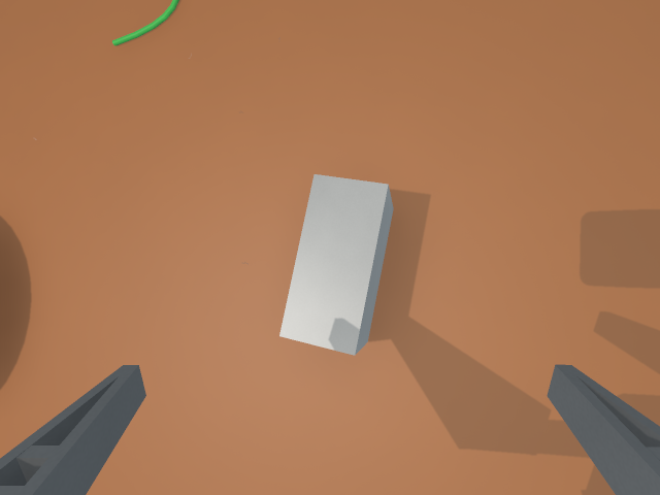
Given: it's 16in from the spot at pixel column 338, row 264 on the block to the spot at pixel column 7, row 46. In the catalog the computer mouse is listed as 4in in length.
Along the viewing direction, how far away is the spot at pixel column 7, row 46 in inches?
Approx. 14in
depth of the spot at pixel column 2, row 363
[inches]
Approx. 12in
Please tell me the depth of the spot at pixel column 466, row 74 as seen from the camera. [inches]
Approx. 10in
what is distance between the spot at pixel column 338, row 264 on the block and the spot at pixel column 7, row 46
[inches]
16in
